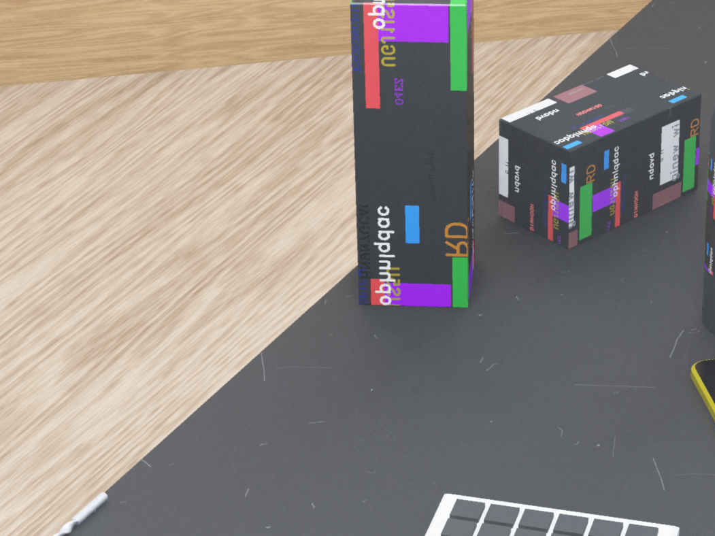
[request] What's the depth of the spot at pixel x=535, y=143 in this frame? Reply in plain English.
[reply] Looks like 1.69 m.
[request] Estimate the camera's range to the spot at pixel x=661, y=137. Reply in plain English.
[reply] Roughly 1.72 m.
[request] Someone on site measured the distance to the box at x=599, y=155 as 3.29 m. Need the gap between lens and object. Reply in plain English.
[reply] The answer is 3.29 m.
